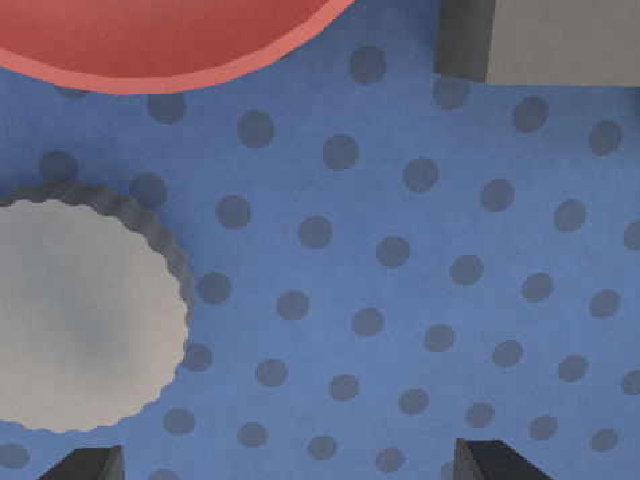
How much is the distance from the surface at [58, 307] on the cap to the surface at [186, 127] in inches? 2 in
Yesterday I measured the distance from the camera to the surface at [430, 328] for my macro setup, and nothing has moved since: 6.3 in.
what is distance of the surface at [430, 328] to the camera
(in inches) 6.3 in
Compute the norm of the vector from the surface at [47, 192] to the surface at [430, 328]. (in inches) 4 in
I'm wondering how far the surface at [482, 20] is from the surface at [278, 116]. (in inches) 1.9 in
